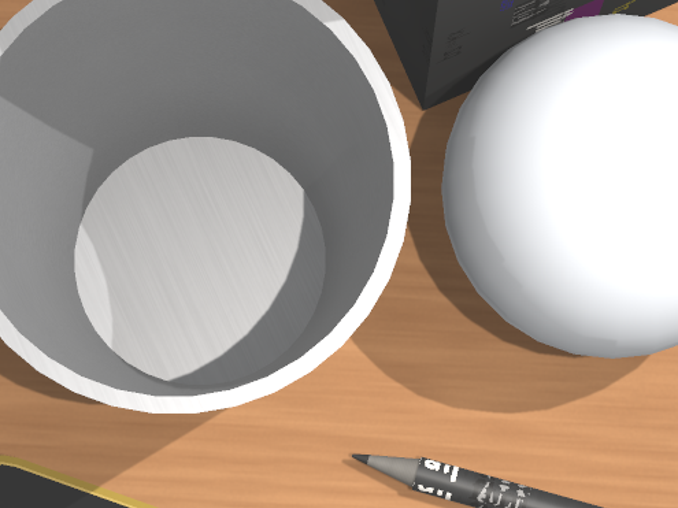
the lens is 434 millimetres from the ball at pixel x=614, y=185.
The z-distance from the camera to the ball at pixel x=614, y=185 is 434 millimetres.
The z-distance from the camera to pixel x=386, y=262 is 411 millimetres.
